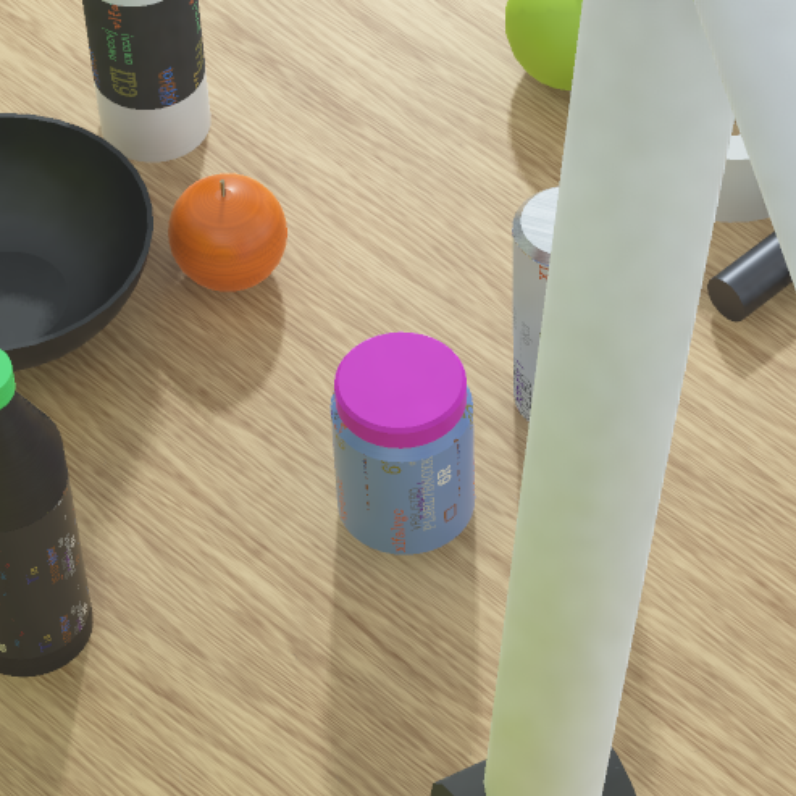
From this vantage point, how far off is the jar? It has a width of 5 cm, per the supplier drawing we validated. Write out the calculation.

True size = 5.0 cm (your figure)
Edges: (333, 446), (471, 441)
Size in pixels = sqrt((471 - 333)^2 + (446 - 441)^2) = 138 px
Focal length ≈ 3450 px
Distance = focal length * true size / size in pixels = 3450 * 5.0 / 138 = 125.0 cm
